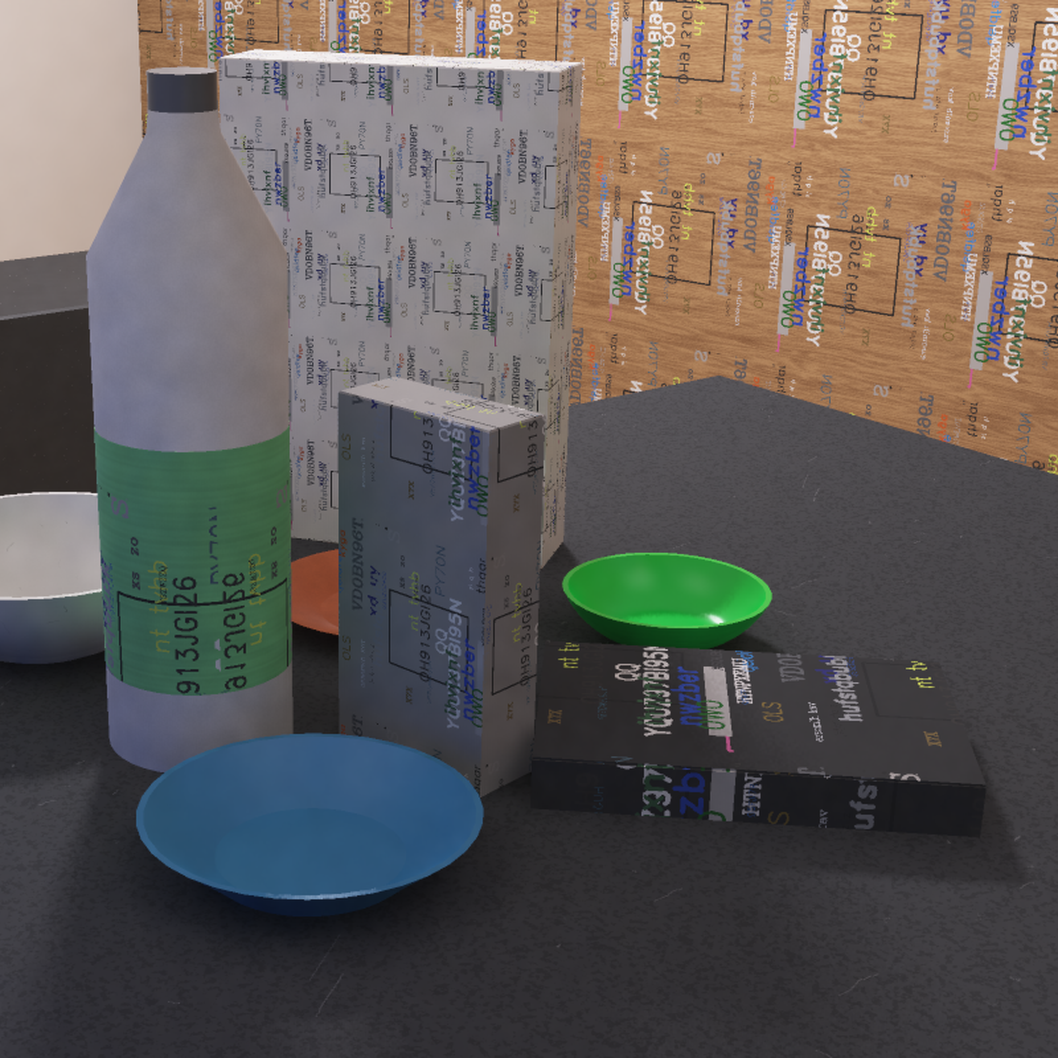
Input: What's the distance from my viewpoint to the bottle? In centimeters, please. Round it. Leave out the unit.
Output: 81
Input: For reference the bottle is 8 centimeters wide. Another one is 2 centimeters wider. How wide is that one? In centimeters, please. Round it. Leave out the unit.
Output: 10
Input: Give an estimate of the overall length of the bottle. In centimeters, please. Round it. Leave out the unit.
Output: 28
